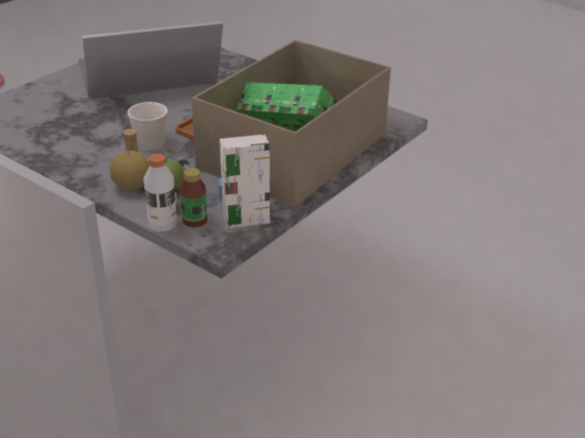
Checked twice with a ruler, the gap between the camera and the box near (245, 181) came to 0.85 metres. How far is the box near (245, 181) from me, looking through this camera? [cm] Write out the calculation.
Distance ≈ 85.0 cm (given)
So the depth is 85.0 cm.
